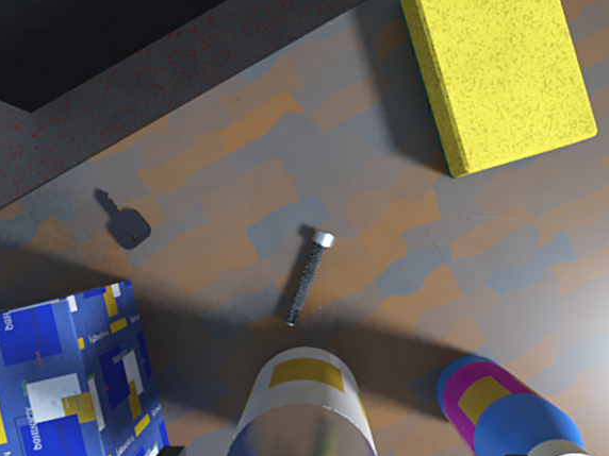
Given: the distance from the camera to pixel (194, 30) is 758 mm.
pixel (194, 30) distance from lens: 758 mm
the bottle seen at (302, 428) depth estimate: 143 mm
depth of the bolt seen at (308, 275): 241 mm
